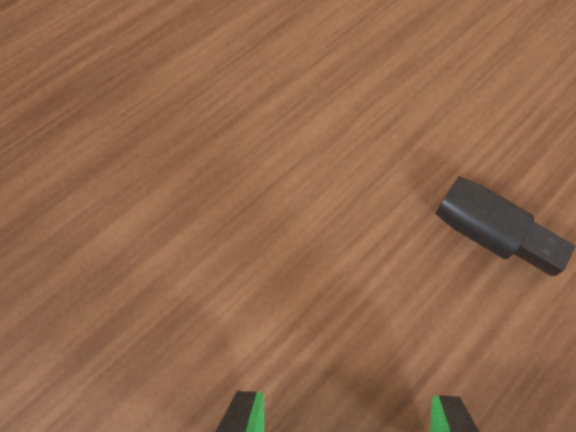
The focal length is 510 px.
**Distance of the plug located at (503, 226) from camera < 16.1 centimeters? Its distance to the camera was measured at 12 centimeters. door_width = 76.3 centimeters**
yes

